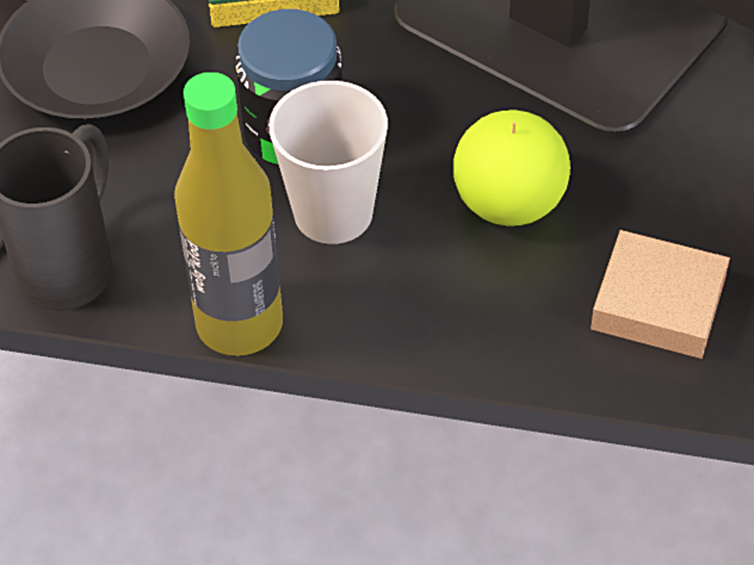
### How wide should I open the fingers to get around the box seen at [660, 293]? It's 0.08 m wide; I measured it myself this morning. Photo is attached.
0.08 m

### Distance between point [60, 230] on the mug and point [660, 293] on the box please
0.42 m

